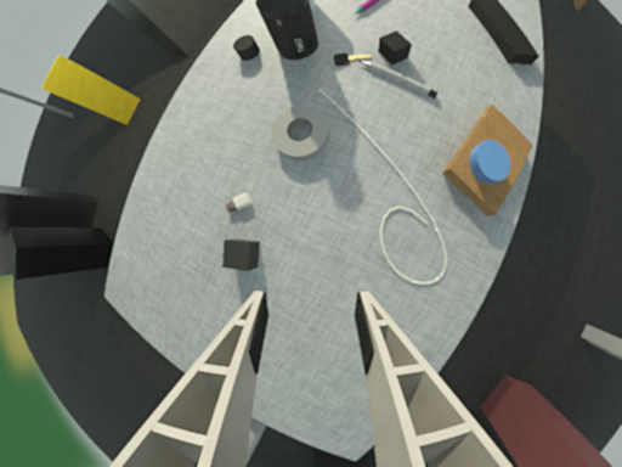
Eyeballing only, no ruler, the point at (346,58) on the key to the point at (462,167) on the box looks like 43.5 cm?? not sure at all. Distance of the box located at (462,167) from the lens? 24.2 cm
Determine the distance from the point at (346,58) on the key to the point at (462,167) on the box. 21.4 cm
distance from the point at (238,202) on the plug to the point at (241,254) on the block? 6.8 cm
